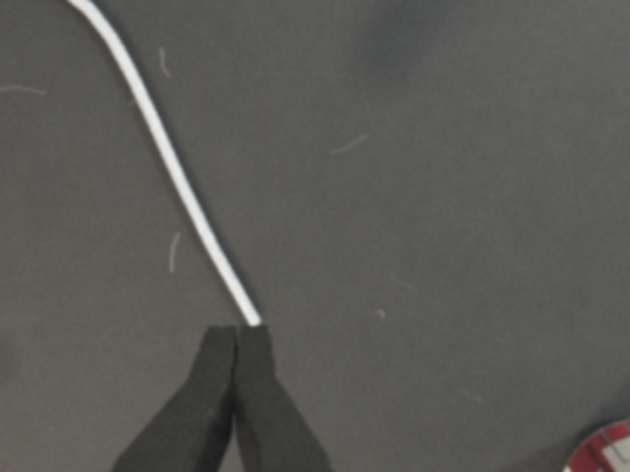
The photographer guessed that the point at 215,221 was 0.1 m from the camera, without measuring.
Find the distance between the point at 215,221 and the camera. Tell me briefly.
Maybe 0.229 m.
